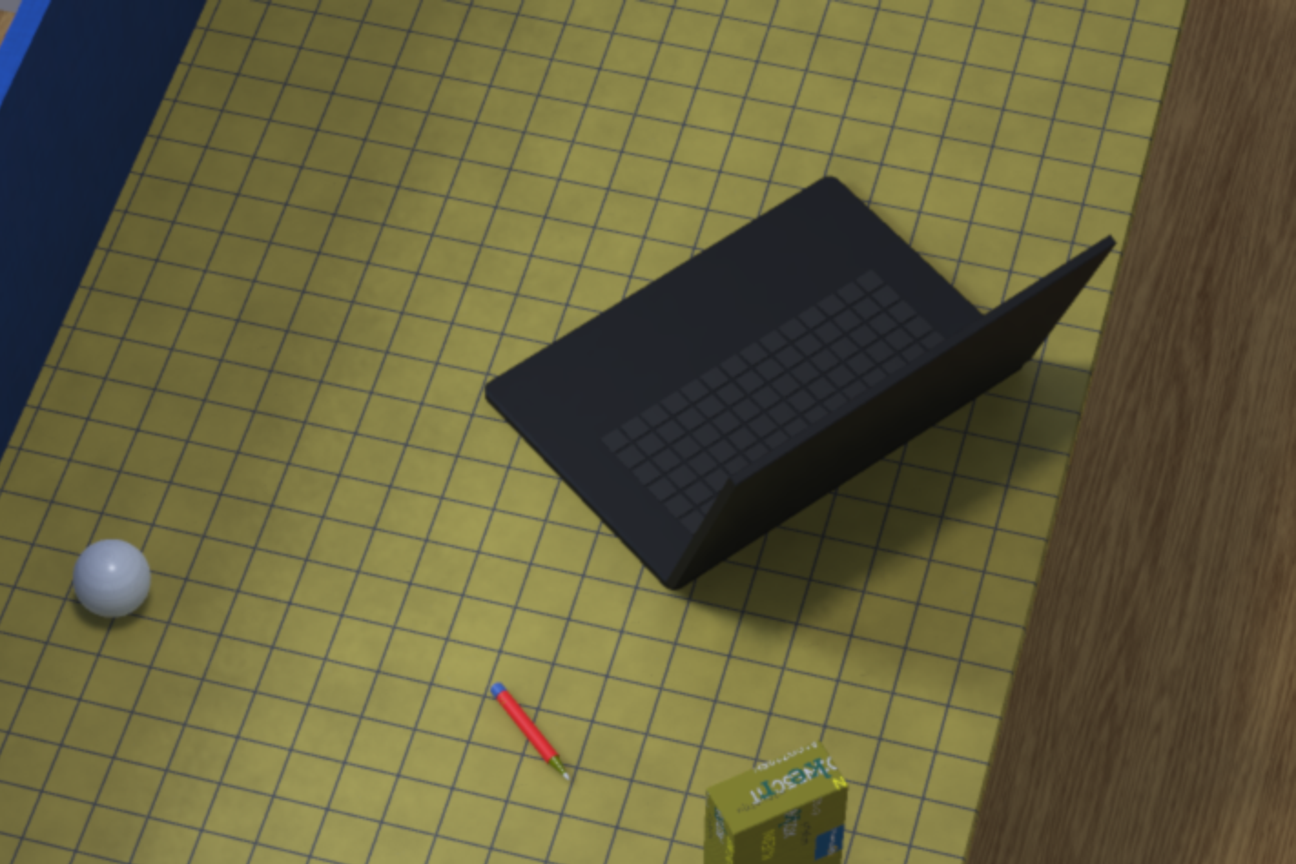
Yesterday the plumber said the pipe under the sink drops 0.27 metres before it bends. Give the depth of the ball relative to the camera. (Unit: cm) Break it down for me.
Actual span ≈ 5.5 cm
Opposite edges: (73, 578), (150, 578)
Apparent span = 150 - 73 = 77 px
Focal length ≈ 3890 px
Distance from the camera = focal length * actual span / apparent span = 3890 * 5.5 / 77 = 277.9 cm
